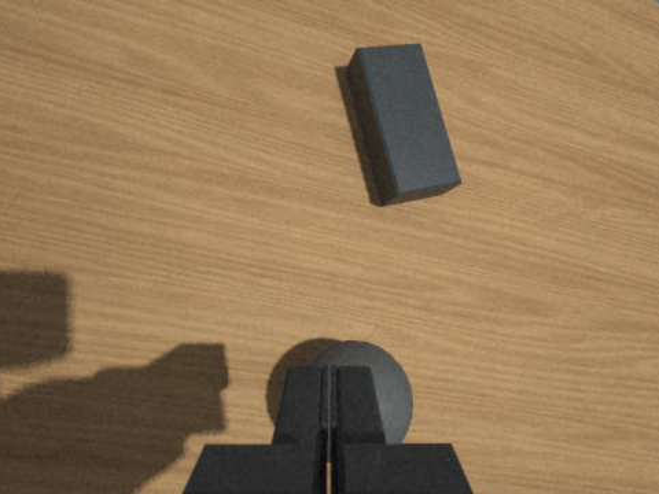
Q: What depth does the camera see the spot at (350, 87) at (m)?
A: 0.259 m.
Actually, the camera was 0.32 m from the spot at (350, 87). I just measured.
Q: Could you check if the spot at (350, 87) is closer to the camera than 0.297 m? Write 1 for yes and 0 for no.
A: 0
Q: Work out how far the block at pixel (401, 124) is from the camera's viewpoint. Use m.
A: 0.293 m.
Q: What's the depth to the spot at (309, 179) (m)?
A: 0.304 m.
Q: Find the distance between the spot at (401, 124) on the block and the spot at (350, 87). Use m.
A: 0.056 m.
